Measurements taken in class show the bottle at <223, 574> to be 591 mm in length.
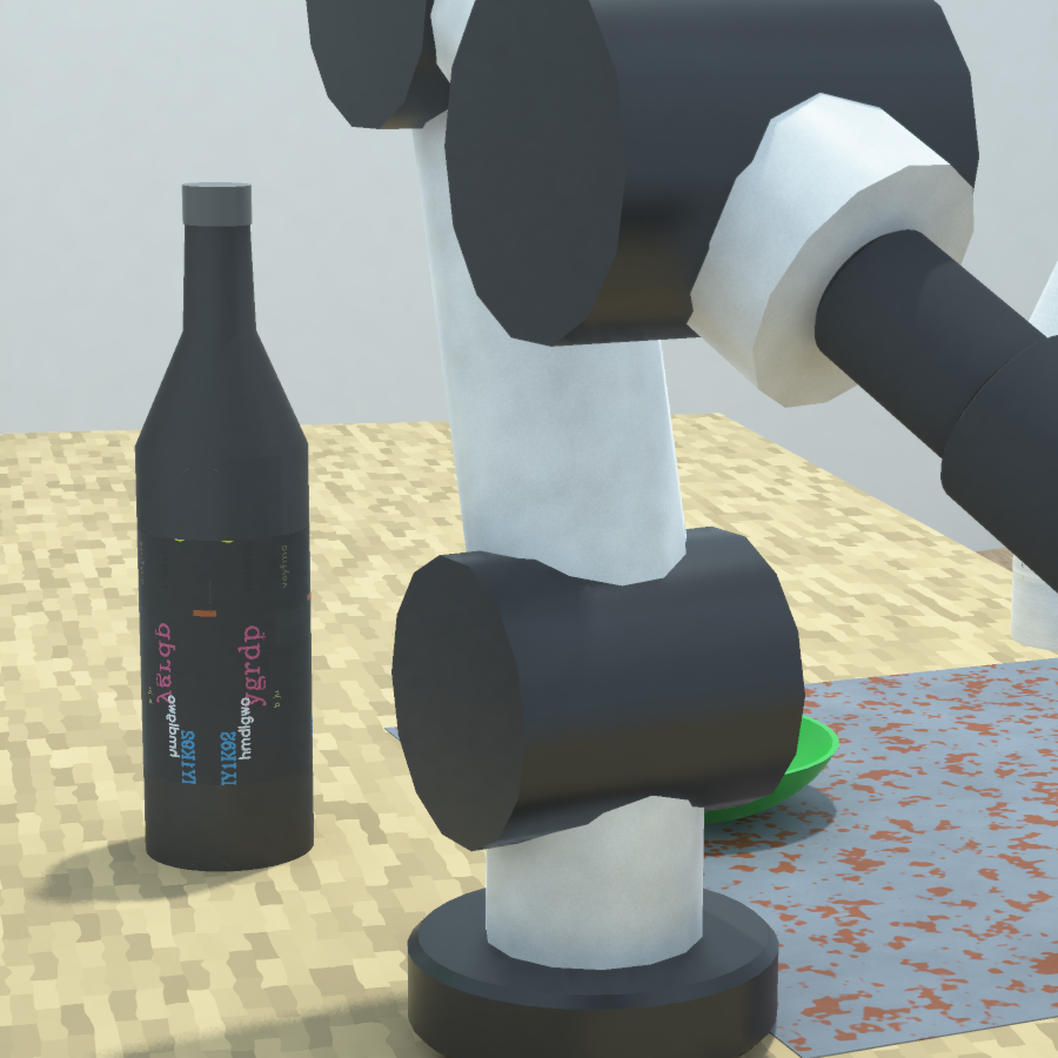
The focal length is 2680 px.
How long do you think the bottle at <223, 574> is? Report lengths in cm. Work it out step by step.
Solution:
Real size ≈ 59.1 cm (given)
Answer: 59.1 cm
